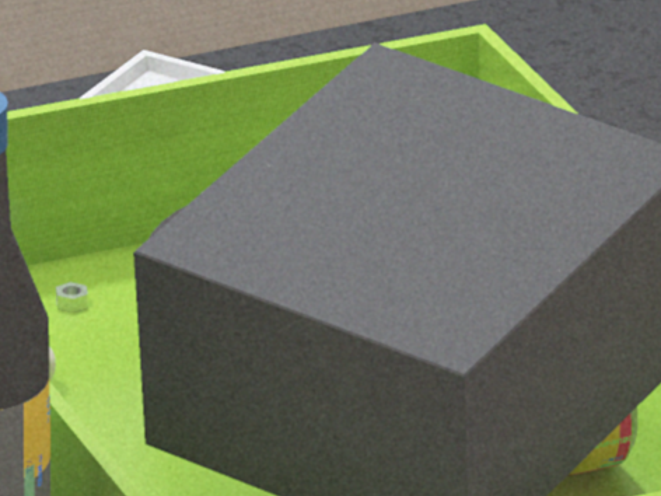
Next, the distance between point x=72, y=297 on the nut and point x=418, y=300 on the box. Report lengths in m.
around 0.31 m
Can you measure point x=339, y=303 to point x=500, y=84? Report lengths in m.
around 0.37 m
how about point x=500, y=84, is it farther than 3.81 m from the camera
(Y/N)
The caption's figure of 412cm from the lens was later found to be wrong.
N
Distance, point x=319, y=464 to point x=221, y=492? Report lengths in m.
around 0.12 m
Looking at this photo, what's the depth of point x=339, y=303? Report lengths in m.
around 2.55 m
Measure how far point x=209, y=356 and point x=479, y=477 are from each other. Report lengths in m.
around 0.12 m
